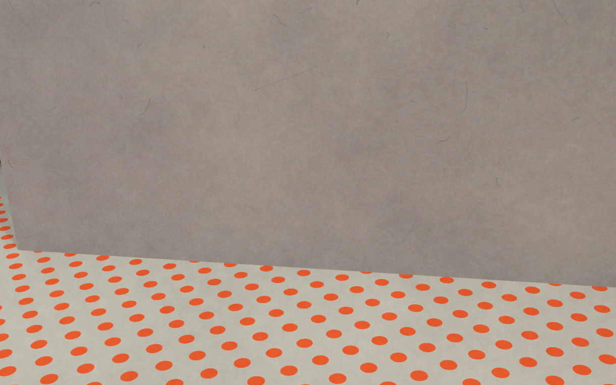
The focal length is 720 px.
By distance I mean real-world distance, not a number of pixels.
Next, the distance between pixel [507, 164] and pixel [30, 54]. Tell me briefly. About 14 cm, straight-line.
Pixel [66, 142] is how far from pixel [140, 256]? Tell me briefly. The distance is about 4.2 cm.
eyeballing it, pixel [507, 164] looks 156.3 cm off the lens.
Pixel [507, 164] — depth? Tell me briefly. Roughly 19.4 cm from the viewpoint.
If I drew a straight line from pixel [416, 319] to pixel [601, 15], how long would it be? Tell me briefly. Looks like 8.9 cm.
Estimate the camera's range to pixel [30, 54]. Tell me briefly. Maybe 21 cm.
